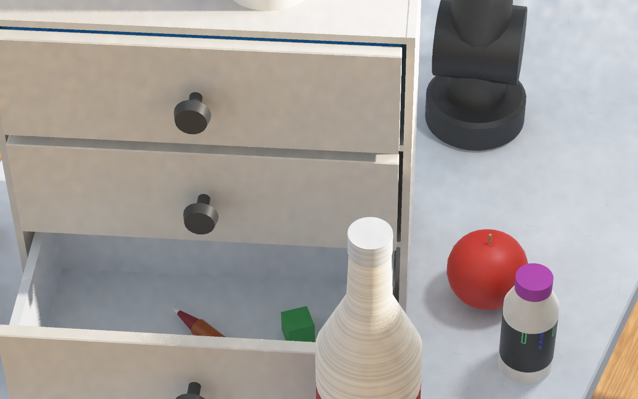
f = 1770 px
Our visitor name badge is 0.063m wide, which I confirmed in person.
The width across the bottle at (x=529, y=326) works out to 0.04m.
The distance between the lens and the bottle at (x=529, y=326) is 1.41m.
